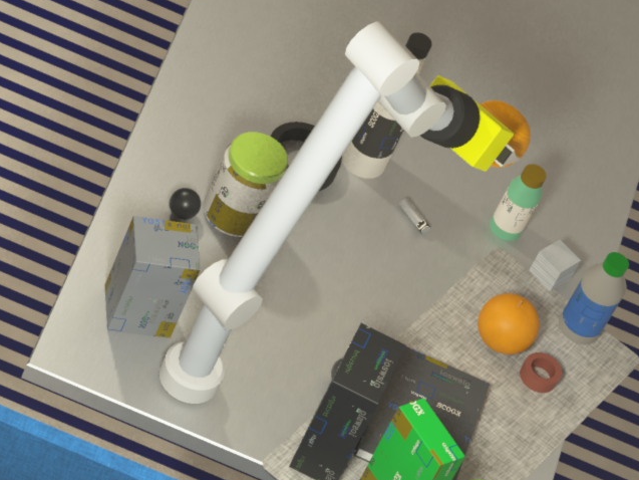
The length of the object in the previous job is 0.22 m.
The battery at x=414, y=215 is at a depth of 4.3 m.
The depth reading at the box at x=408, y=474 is 3.89 m.
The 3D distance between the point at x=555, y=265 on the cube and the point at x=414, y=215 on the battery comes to 0.19 m.
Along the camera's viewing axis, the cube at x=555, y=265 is 4.28 m out.
